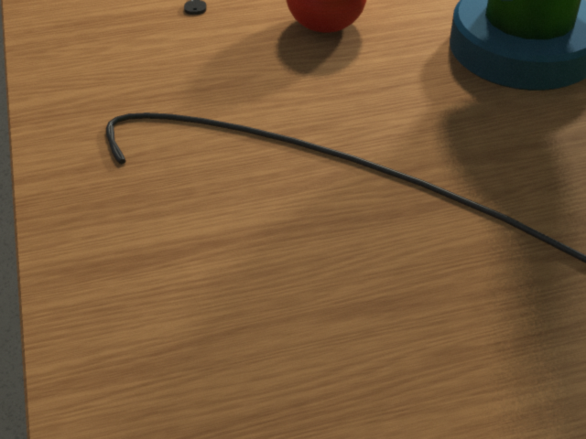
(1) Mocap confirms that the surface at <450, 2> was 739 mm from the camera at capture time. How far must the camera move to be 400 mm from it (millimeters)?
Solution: 339
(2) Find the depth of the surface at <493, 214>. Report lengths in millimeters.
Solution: 539
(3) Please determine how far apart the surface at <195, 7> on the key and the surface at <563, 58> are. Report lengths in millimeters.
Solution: 308
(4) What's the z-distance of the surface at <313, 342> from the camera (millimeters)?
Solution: 469
